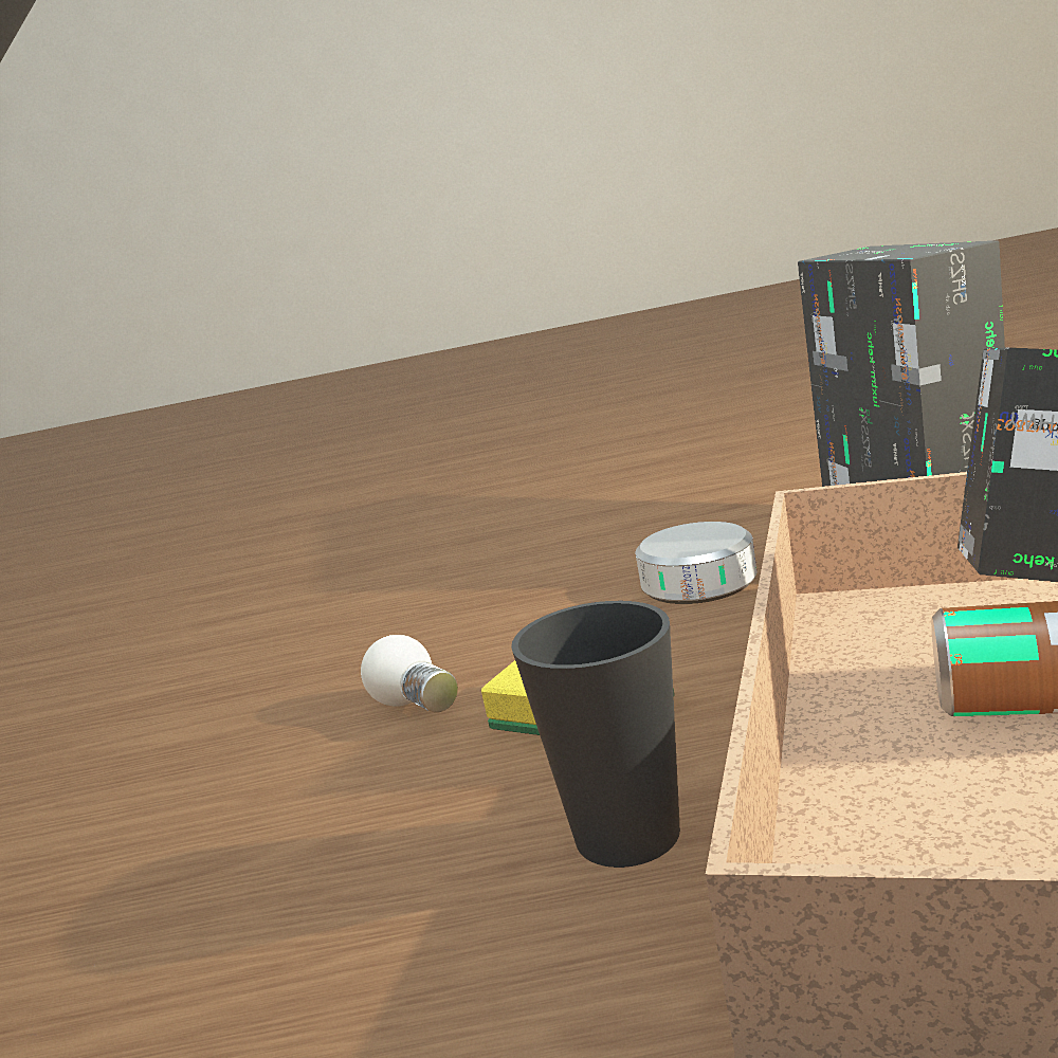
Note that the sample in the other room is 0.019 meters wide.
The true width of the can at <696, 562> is 0.08 meters.
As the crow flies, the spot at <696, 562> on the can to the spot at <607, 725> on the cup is 0.3 meters.
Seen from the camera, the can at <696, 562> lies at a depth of 0.69 meters.
